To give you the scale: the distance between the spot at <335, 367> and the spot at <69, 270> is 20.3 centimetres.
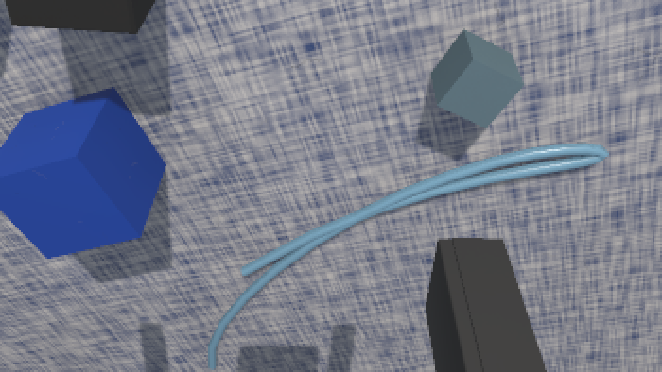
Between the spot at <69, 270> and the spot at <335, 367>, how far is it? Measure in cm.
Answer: 20.3 centimetres
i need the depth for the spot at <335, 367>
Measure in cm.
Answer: 45.5 centimetres
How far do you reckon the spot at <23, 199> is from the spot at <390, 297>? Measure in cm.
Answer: 22.9 centimetres
